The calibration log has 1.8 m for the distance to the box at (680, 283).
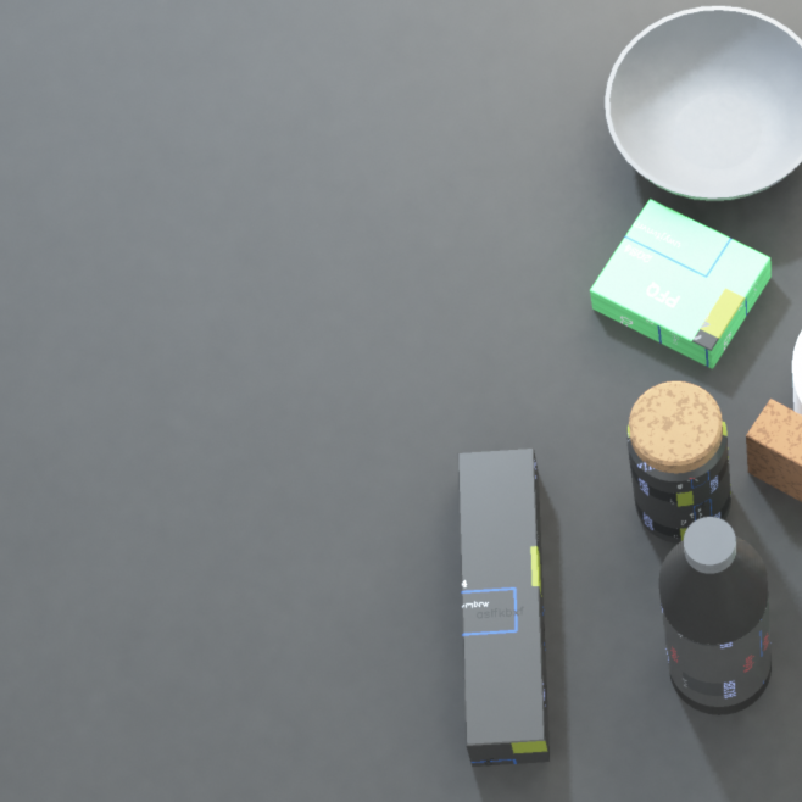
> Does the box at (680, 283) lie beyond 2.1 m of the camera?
No.
